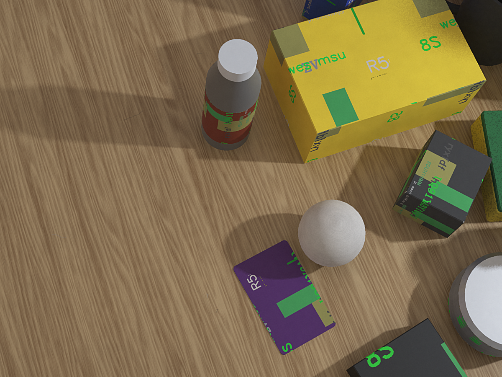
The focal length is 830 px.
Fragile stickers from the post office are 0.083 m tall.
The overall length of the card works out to 0.085 m.
